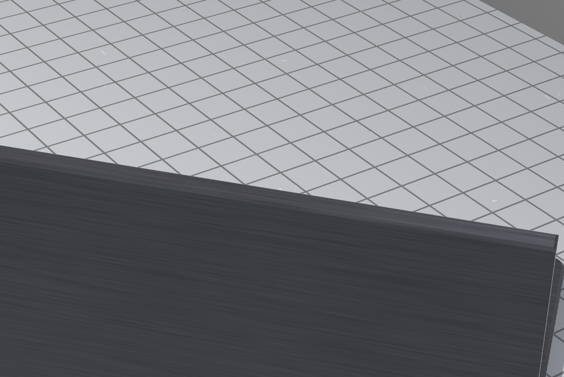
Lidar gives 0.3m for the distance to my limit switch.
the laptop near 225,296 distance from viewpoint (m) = 0.59
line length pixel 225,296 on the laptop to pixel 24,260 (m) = 0.09
